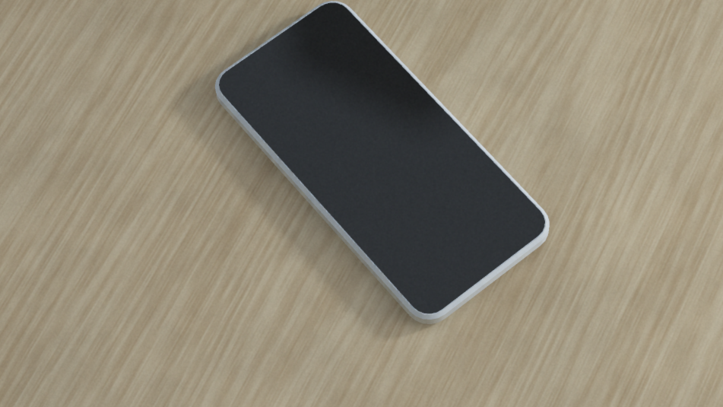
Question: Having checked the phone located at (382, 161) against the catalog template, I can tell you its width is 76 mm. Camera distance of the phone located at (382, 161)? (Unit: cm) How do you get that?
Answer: True span = 7.6 cm (your figure)
Edge pixels: (319, 213), (442, 104)
Span in the image = √((442 − 319)² + (213 − 104)²) = 164 px
Focal length ≈ 1820 px
Depth = focal length × true span / span in the image = 1820 × 7.6 / 164 = 84.3 cm
